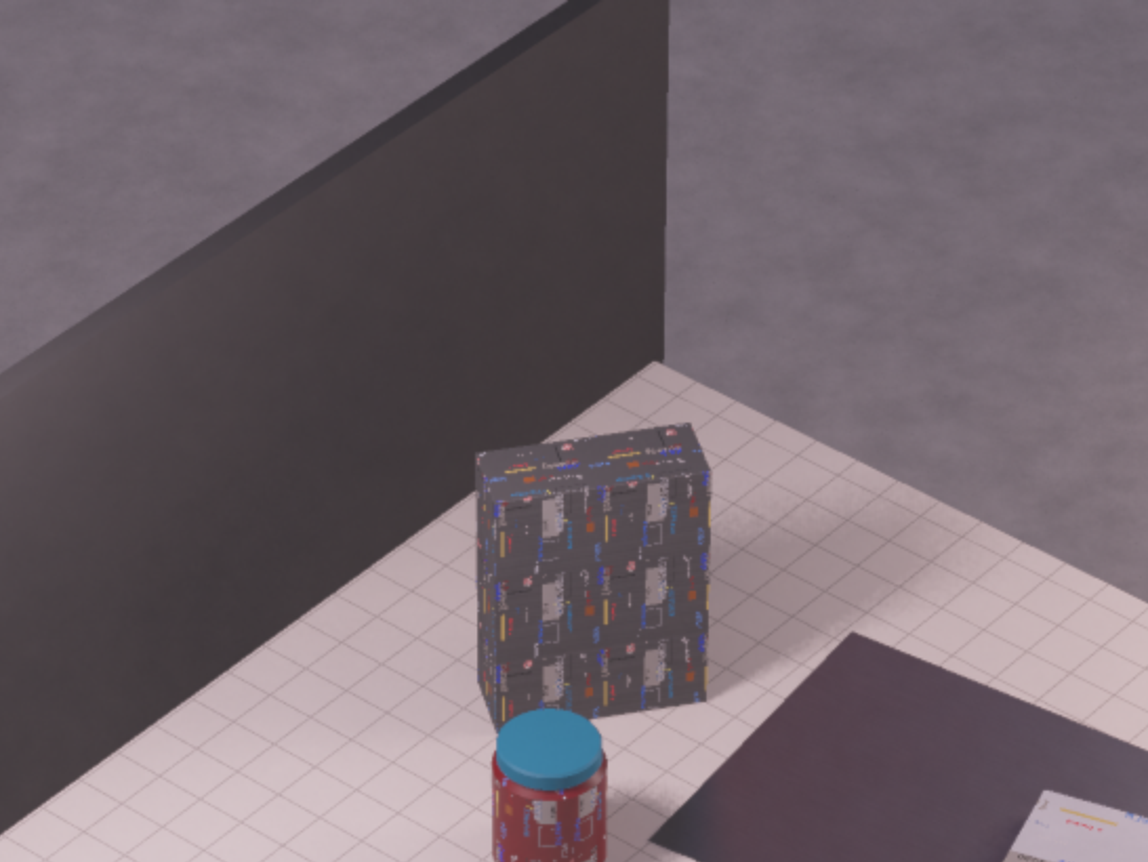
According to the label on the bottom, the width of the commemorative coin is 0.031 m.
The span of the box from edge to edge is 0.17 m.
